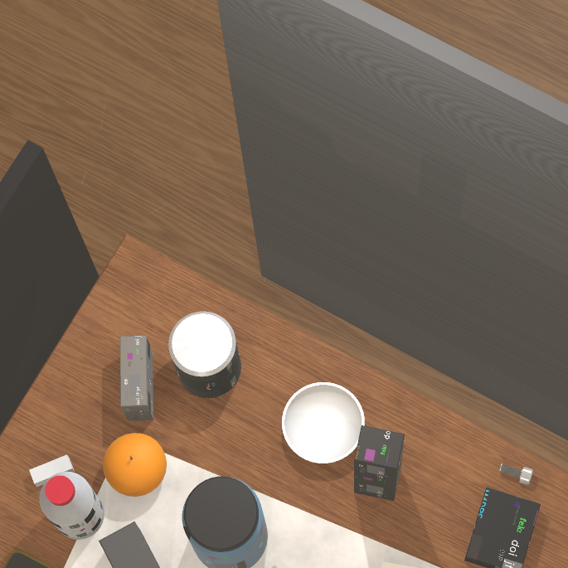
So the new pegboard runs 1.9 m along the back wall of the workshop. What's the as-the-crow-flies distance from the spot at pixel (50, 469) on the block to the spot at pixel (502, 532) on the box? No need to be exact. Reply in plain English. About 0.5 m apart.
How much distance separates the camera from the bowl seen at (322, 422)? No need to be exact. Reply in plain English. Somewhere near 2.2 m.
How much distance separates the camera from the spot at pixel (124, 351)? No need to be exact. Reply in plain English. 2.1 m.
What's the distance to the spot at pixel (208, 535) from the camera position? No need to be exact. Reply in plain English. Roughly 2 m from the viewpoint.
